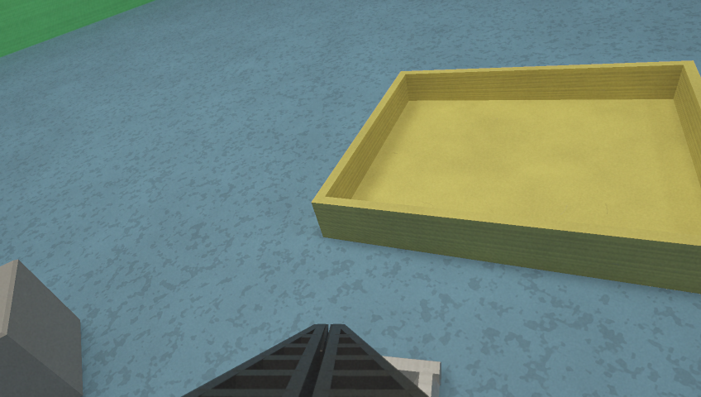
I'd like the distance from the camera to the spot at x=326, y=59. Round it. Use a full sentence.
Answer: The depth of the spot at x=326, y=59 is 41 cm.
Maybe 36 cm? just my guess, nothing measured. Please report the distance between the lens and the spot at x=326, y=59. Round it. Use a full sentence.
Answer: Measured from the camera, the spot at x=326, y=59 is 41 cm away.
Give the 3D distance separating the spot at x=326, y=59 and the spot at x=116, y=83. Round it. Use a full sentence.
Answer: The vector from the spot at x=326, y=59 to the spot at x=116, y=83 has a length of 27 cm.
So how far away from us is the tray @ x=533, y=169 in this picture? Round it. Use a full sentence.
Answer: The tray @ x=533, y=169 sits 21 cm from the camera.
